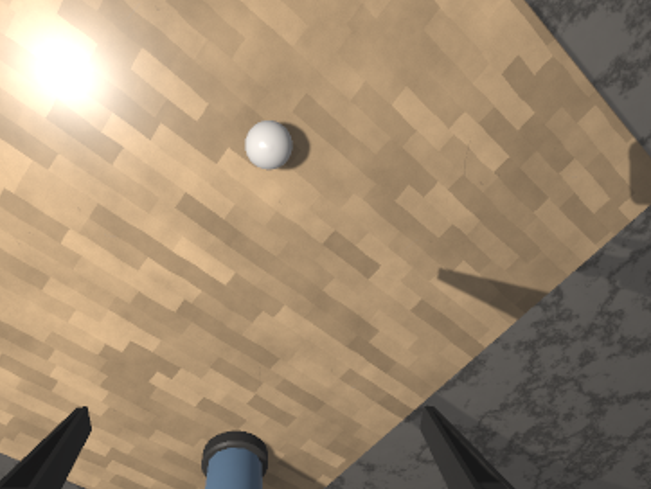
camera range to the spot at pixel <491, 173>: 41.6 centimetres.
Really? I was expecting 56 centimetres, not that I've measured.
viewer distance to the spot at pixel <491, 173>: 41.6 centimetres.
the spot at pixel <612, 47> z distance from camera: 134.1 centimetres.
